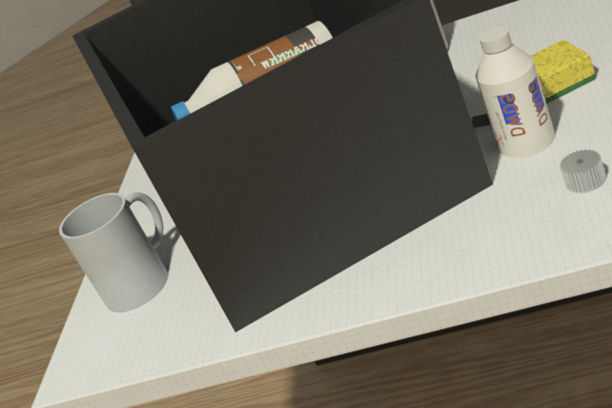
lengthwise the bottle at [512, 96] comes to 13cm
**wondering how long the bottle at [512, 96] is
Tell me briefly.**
The span of the bottle at [512, 96] along its longest direction is 13cm.

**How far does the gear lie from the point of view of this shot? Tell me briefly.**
The camera sees the gear at a depth of 85.9cm.

